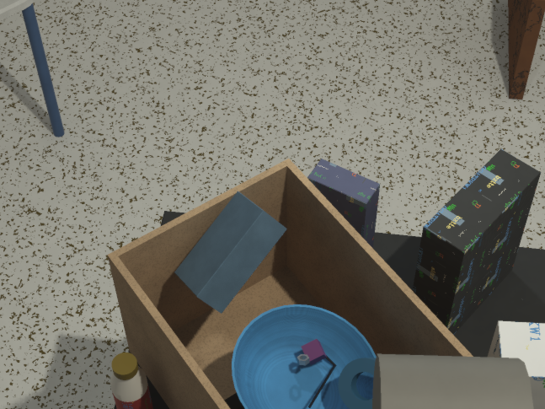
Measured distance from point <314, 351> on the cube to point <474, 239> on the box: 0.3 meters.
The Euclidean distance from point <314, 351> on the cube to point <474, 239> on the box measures 0.3 meters.
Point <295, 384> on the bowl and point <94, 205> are 1.79 meters apart.
